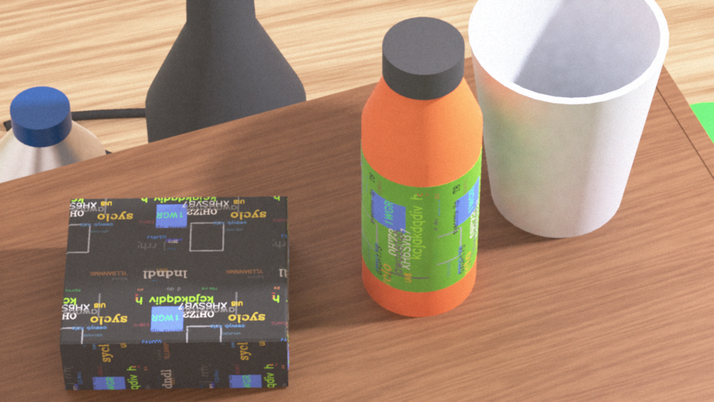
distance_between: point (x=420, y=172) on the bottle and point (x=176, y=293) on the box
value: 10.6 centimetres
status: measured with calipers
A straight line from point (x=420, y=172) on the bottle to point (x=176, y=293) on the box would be 10.6 centimetres long.
